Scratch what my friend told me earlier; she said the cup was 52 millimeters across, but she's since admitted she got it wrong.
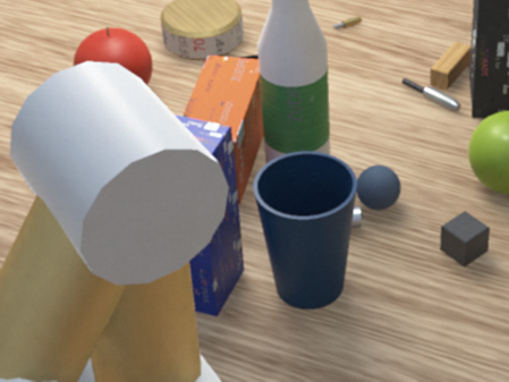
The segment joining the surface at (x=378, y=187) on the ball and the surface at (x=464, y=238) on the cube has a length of 94 millimeters.
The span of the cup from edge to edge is 70 millimeters.
